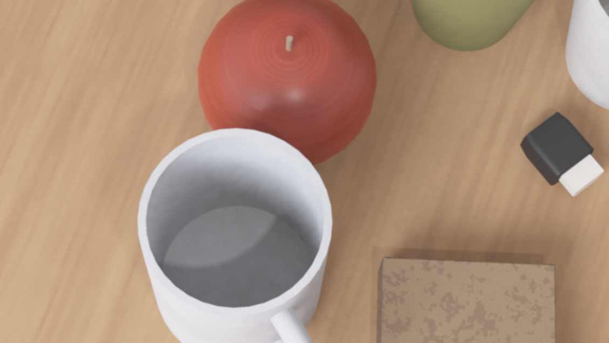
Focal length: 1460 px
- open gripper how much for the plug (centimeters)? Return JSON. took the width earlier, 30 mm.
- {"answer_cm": 3}
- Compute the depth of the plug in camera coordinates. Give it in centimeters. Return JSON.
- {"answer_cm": 56.5}
